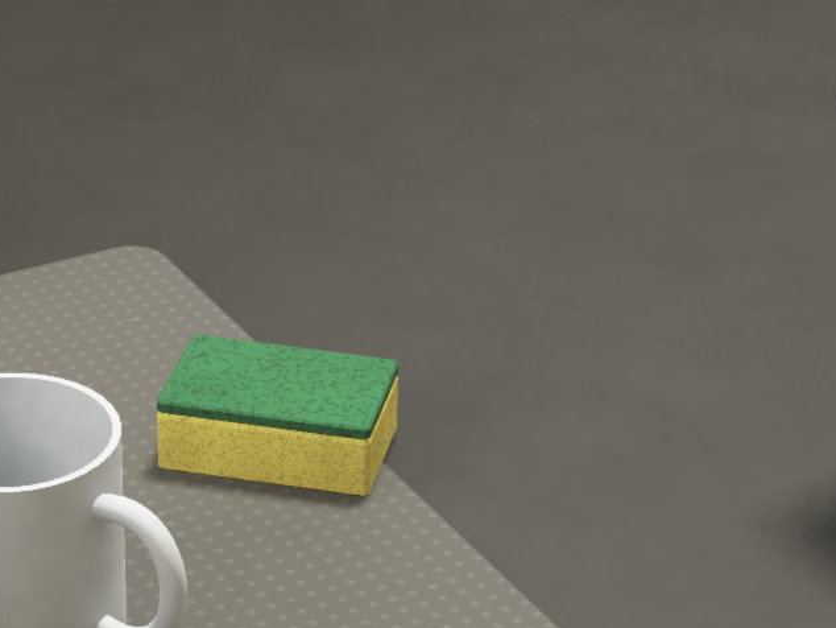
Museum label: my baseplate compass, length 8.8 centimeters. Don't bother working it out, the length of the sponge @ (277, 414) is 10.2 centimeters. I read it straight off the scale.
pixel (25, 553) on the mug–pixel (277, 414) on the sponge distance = 18.2 centimeters
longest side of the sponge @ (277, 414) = 10.2 centimeters
